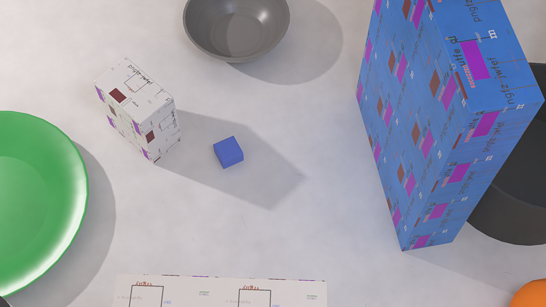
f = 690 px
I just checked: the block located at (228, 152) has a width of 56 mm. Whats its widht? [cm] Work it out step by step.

Actual size ≈ 5.6 cm (as stated)
There's nothing to calculate: the width is 5.6 cm.
